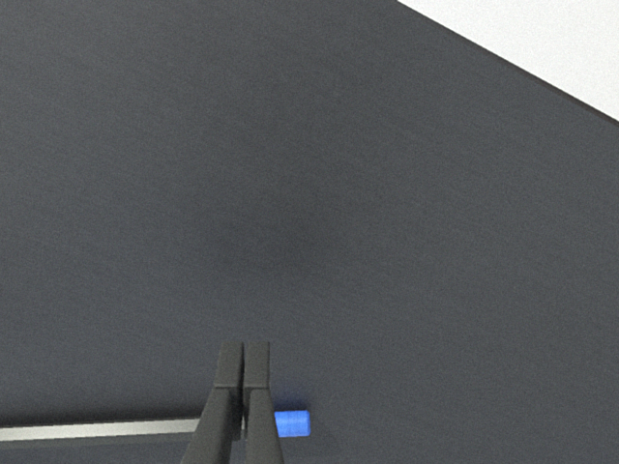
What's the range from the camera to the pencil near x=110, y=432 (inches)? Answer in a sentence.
The range from the camera to the pencil near x=110, y=432 is 7.5 inches.

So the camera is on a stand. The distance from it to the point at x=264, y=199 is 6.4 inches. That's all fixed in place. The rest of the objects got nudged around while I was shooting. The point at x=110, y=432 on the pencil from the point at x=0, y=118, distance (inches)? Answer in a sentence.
The distance from the point at x=110, y=432 on the pencil to the point at x=0, y=118 is 4.9 inches.

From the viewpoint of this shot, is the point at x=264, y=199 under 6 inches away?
nope

